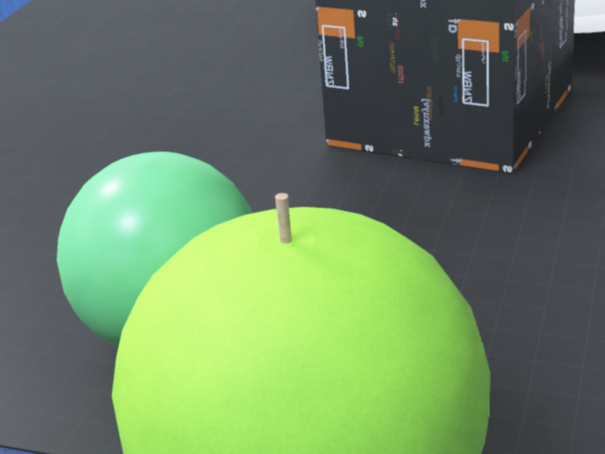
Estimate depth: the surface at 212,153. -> Approx. 42.9 centimetres
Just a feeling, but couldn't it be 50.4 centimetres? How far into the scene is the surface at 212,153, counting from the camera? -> Approx. 42.9 centimetres
